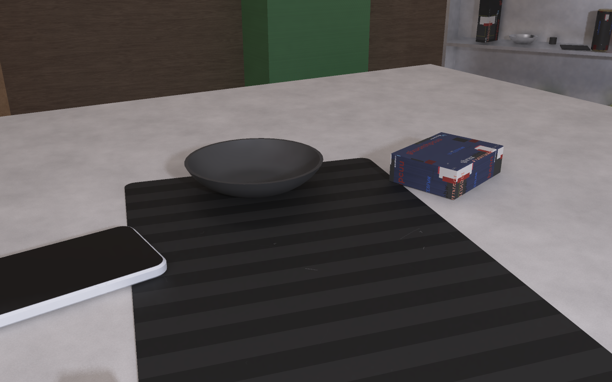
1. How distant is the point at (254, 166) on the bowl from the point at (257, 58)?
Looks like 2400 mm.
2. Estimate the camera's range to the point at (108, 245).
I'd say 410 mm.
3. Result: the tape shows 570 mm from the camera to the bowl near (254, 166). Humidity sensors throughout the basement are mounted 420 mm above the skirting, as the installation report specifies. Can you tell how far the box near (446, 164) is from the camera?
Depth: 506 mm.
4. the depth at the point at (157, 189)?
That's 530 mm.
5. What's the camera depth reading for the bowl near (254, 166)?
You said it's 570 mm.
